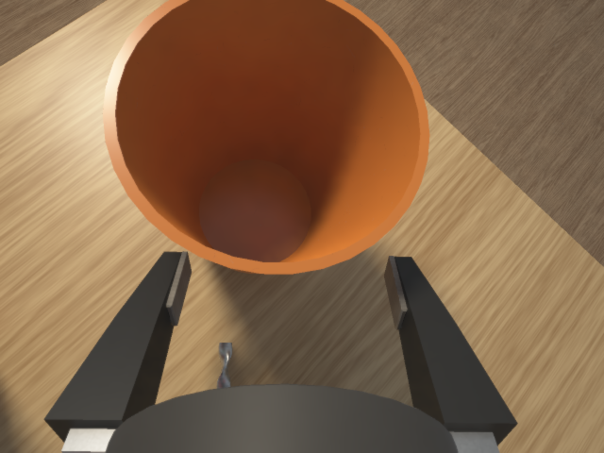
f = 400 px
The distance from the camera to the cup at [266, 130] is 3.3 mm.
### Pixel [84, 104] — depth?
212 mm

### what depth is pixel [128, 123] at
115 mm

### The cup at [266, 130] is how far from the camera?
3.3 mm can't be right. It looks like about 193 mm.

